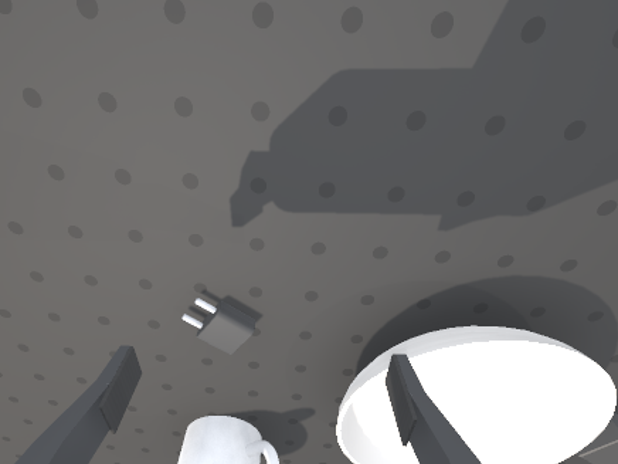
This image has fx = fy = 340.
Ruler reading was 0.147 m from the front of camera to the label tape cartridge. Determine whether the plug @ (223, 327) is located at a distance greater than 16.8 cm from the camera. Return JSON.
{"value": true}
